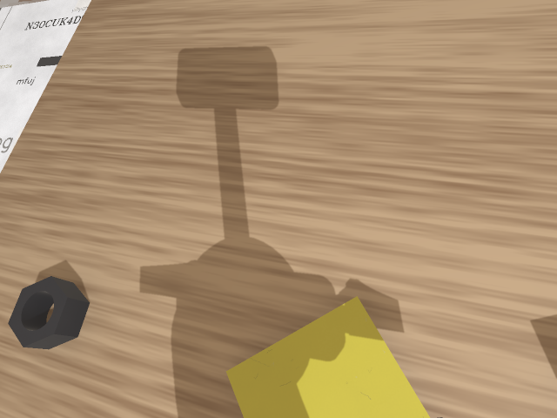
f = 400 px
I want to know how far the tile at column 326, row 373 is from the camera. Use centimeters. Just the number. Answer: 20
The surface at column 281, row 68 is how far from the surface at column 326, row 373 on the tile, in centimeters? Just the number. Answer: 21
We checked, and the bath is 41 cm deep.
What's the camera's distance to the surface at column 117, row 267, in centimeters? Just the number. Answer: 27
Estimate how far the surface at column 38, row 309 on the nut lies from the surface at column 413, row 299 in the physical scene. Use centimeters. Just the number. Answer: 24
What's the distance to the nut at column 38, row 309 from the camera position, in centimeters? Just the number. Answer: 26
